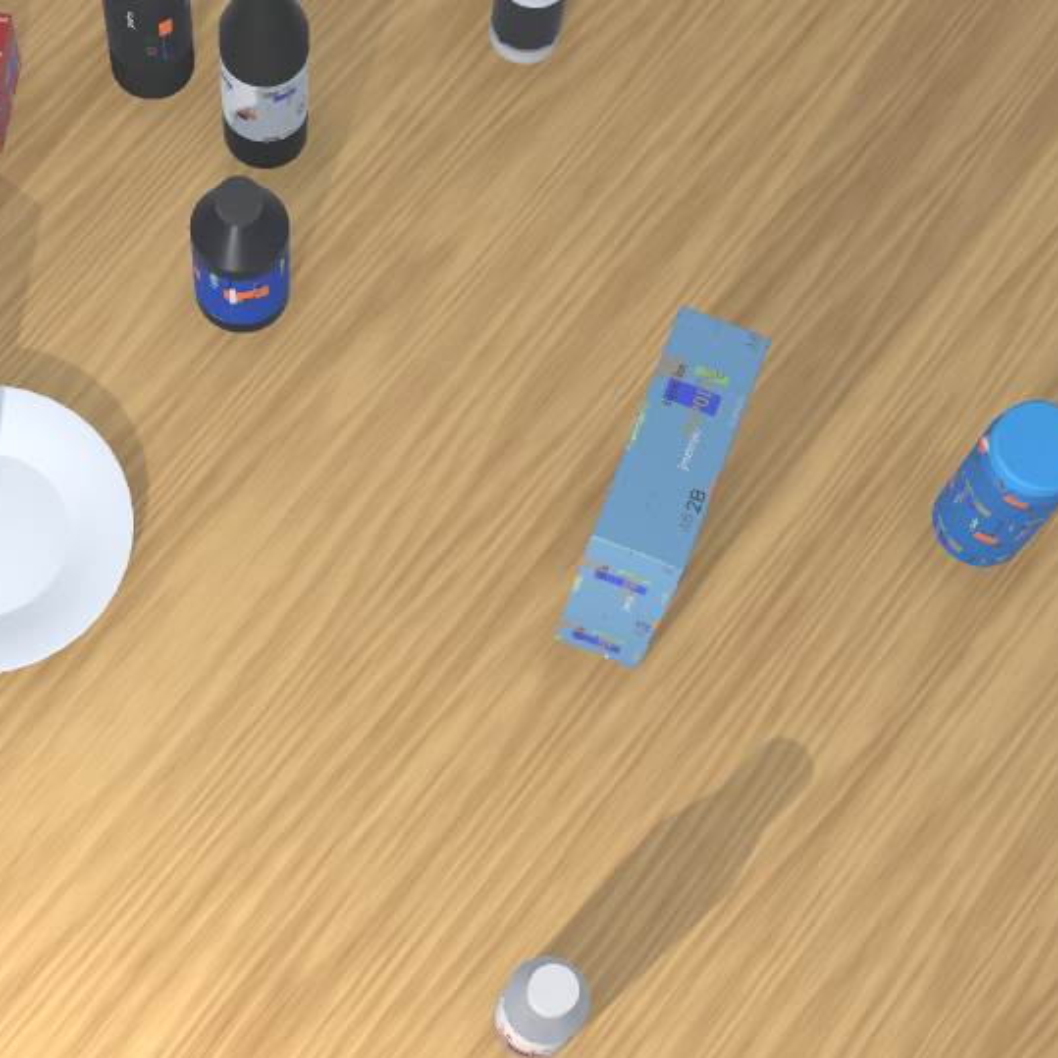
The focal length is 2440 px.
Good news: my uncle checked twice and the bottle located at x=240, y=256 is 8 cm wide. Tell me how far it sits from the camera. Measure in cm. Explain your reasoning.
Actual span ≈ 8.0 cm (given)
Endpoints: (193, 254), (289, 254)
Apparent span = 289 − 193 = 96 px
Distance = focal length × actual span ÷ apparent span = 2440 × 8.0 ÷ 96 = 203.3 cm
